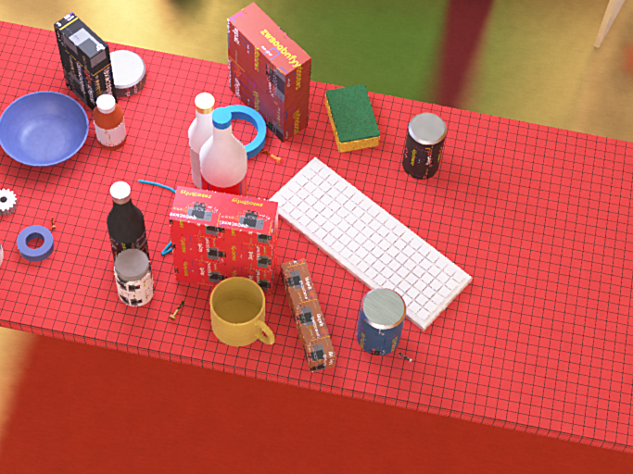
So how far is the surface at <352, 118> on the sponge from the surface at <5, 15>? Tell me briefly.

roughly 1.3 meters

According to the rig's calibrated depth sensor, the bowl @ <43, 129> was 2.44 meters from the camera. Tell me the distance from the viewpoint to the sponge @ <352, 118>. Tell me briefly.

2.44 meters.

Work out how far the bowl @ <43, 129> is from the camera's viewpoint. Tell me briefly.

Depth: 2.44 meters.

